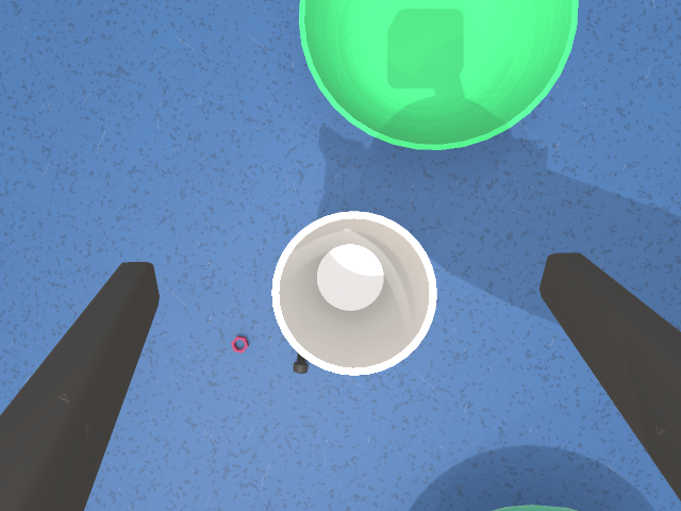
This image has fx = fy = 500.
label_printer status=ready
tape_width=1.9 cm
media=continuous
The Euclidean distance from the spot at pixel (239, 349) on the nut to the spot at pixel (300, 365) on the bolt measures 4.1 cm.
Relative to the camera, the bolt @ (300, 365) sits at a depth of 31.3 cm.
